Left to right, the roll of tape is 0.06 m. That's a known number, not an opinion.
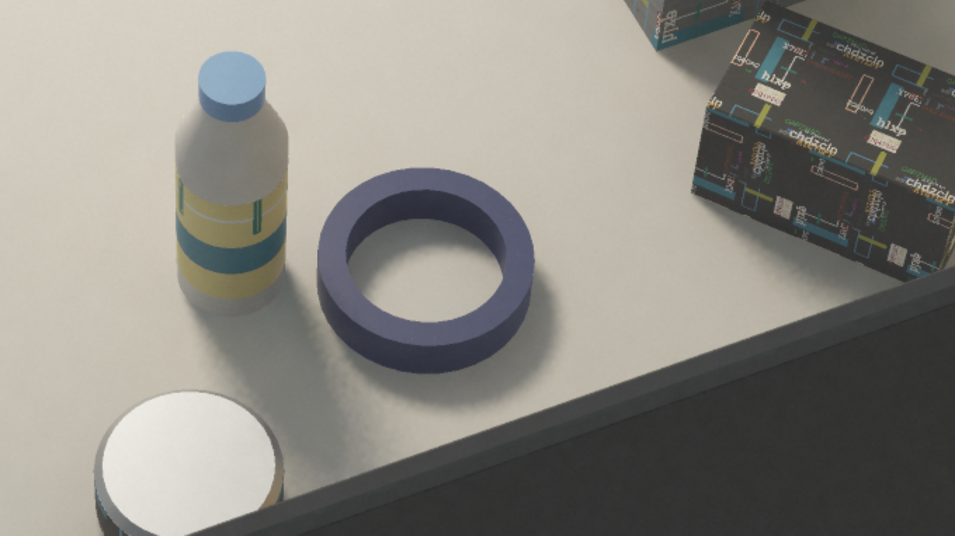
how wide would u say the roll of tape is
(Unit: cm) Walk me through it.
Physical span ≈ 6.0 cm, as given
Answer: 6.0 cm
